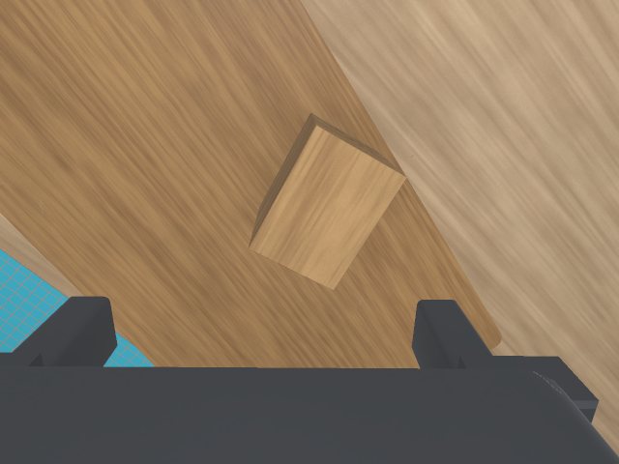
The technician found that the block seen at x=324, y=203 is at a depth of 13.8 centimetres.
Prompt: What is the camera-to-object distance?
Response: 13.8 centimetres

